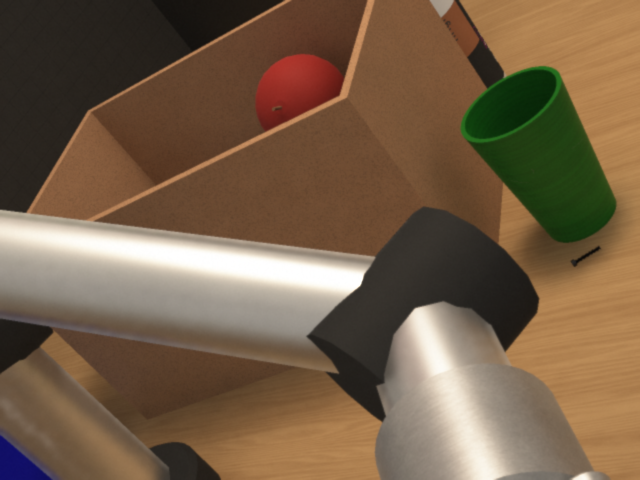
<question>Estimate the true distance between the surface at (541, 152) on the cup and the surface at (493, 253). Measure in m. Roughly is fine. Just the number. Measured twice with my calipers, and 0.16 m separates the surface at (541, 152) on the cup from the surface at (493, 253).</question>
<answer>0.16</answer>
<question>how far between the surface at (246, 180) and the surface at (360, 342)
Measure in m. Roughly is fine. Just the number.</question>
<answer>0.19</answer>
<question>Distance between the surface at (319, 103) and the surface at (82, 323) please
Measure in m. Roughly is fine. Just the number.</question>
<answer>0.25</answer>
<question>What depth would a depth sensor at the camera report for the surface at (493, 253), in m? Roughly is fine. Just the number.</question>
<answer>0.34</answer>
